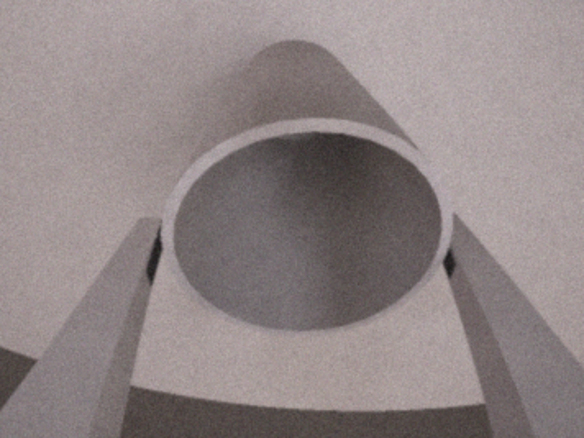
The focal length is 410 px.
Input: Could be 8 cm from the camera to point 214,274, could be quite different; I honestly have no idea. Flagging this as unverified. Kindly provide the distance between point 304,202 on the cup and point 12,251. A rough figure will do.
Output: About 23 cm apart.
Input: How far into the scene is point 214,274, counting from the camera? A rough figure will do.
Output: Looks like 12 cm.
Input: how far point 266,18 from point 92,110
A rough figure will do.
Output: I get 10 cm.
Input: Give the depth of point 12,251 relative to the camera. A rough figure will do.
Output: Estimated at 25 cm.
